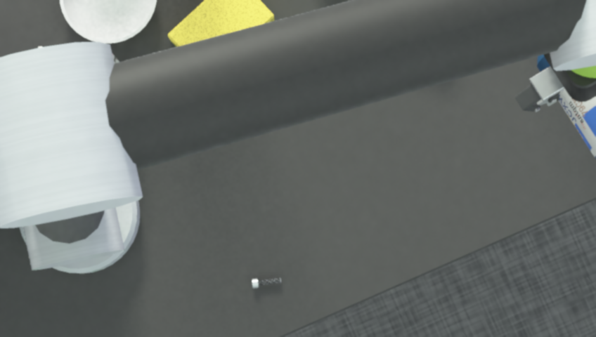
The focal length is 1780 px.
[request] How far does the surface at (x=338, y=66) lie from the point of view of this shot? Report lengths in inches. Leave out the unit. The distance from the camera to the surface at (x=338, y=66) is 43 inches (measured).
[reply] 43
